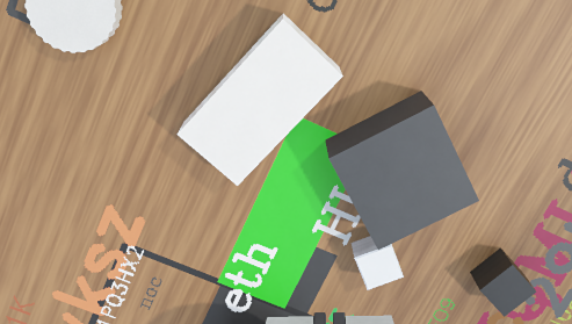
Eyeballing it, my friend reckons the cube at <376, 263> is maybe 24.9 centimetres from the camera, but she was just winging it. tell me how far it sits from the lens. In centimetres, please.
35.9
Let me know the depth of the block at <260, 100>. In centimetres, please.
32.9
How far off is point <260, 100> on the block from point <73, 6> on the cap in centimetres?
9.4
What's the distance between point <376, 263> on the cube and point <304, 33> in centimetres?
12.1
